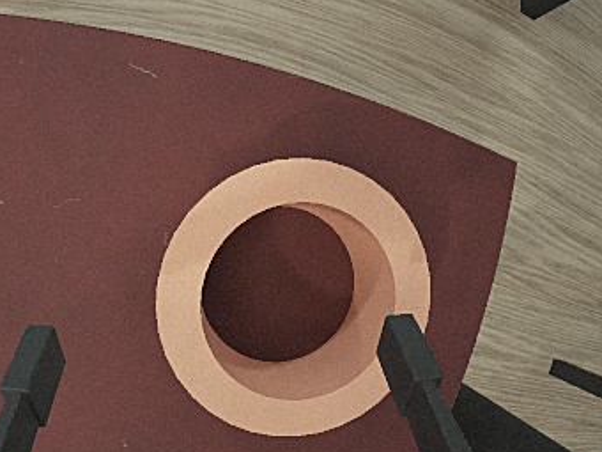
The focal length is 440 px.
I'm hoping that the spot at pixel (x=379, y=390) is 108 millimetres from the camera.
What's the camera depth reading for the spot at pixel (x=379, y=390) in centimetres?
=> approximately 17.1 cm
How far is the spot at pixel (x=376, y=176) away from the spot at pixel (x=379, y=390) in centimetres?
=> approximately 10.3 cm
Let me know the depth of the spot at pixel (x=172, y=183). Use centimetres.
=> approximately 19.7 cm
